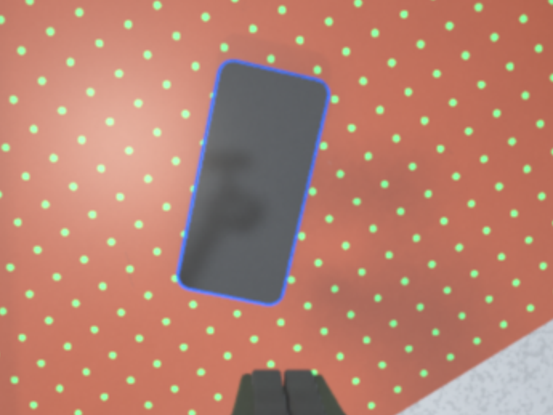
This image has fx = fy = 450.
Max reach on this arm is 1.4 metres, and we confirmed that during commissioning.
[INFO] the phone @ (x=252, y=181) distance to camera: 0.28 metres
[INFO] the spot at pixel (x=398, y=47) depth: 0.29 metres
